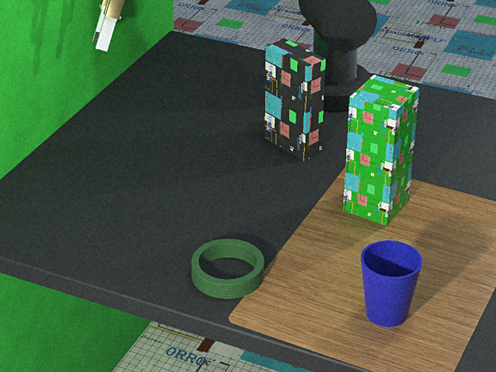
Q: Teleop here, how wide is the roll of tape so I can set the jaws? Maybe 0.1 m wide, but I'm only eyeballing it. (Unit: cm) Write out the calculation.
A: Distance: about 145.6 cm
Edge pixels: (191, 268), (263, 268)
Span in pixels = 263 - 191 = 72 px
Focal length: about 1130 px
Actual span = distance * span in pixels / focal length = 145.6 * 72 / 1130 = 9.3 cm
